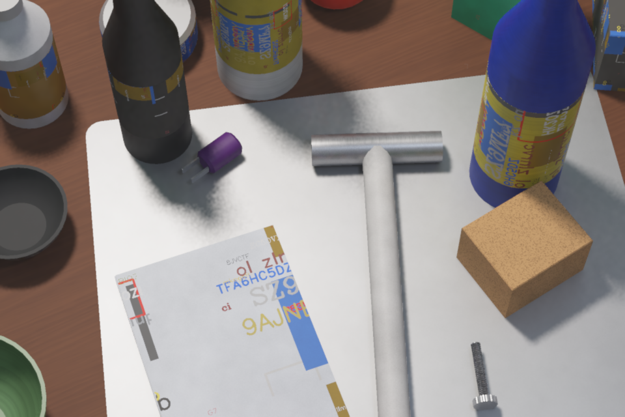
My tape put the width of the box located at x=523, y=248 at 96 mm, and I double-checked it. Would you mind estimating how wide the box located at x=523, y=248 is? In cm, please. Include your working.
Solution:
Physical size = 9.6 cm (as stated)
There's nothing to calculate: the width is 9.6 cm.
